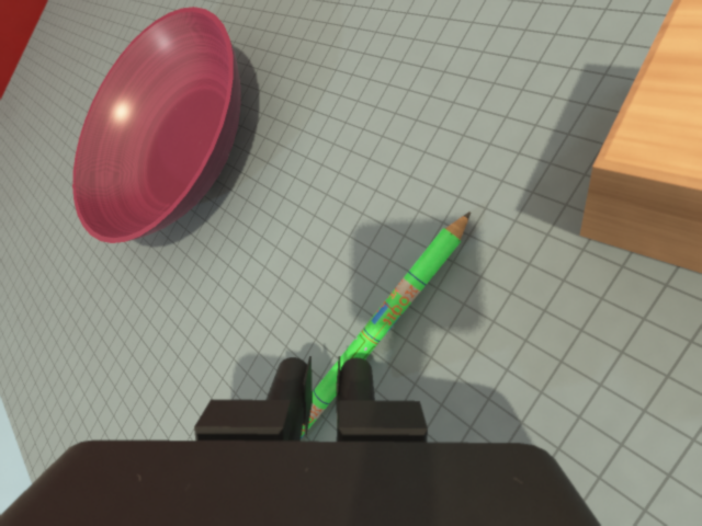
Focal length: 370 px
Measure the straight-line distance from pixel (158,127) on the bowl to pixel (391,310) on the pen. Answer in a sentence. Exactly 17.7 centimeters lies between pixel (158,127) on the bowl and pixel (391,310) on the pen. Measured in 3D, the distance from pixel (158,127) on the bowl to pixel (391,310) on the pen is 17.7 centimeters.
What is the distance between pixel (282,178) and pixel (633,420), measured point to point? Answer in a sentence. In the real scene, pixel (282,178) and pixel (633,420) are separated by 14 centimeters, point to point.
